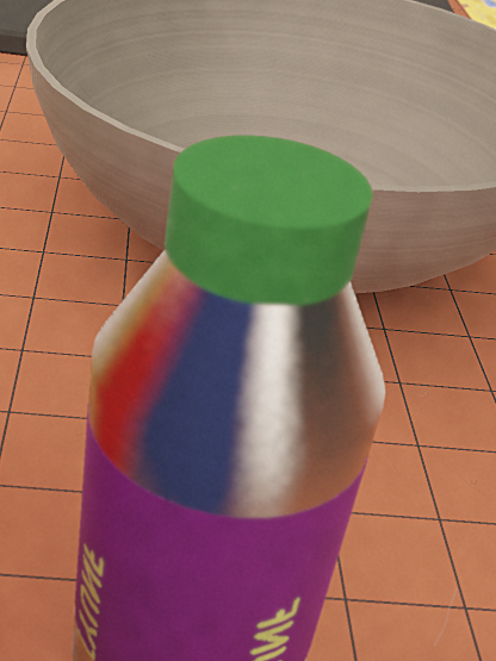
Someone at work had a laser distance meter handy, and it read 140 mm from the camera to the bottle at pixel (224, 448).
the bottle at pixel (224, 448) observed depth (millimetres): 140
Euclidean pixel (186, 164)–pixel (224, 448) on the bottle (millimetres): 41
